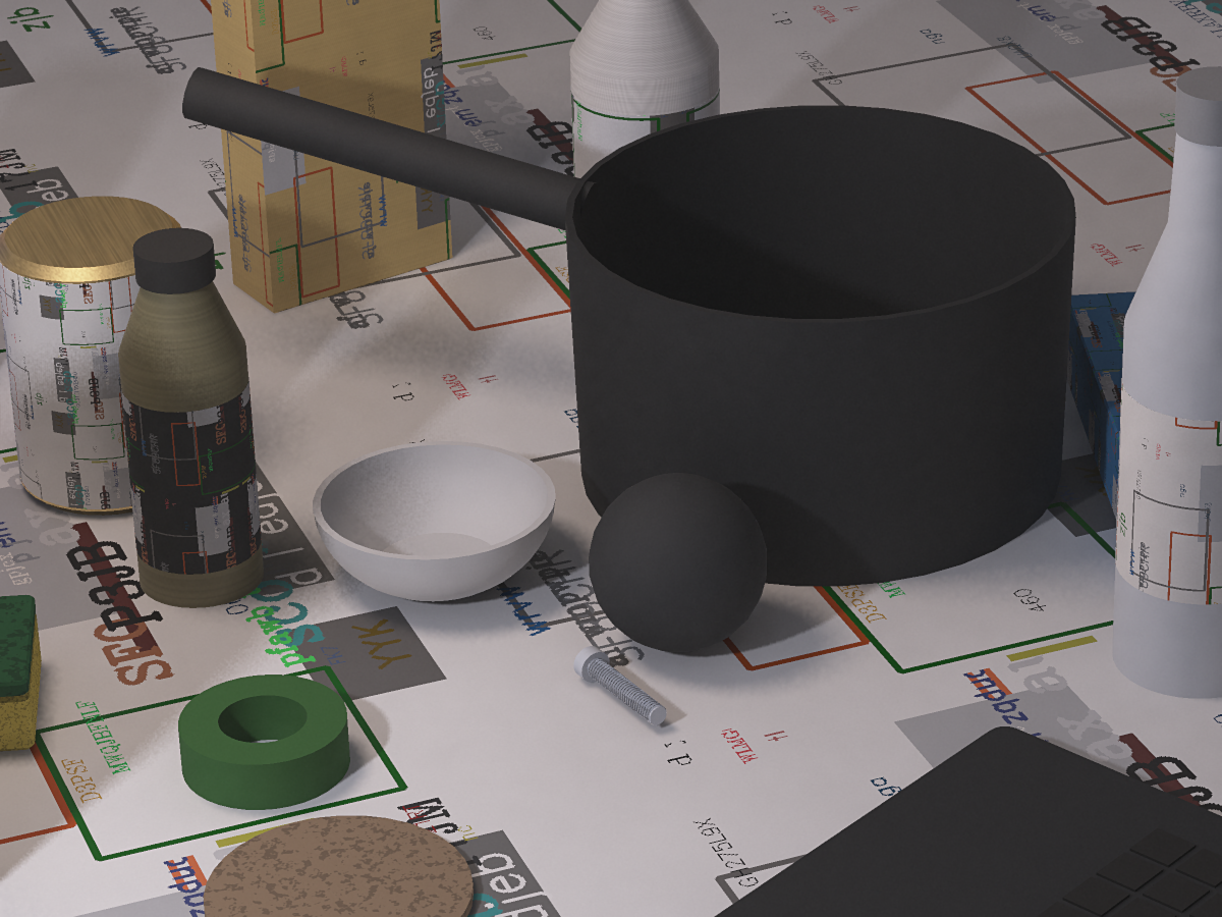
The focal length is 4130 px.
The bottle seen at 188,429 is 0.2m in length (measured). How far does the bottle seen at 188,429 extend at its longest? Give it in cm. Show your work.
True span = 20.0 cm, as given
There's nothing to calculate: the length is 20.0 cm.
